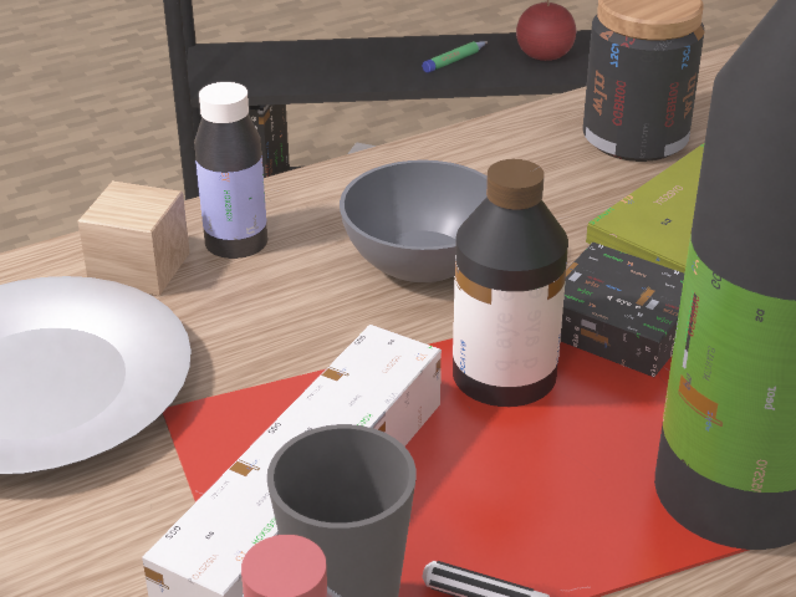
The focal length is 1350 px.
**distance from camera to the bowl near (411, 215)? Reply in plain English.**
In camera coordinates, the bowl near (411, 215) has a depth of 911 mm.

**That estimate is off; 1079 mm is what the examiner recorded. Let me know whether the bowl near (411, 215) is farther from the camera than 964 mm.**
yes

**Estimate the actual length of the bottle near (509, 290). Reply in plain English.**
The overall length of the bottle near (509, 290) works out to 169 mm.

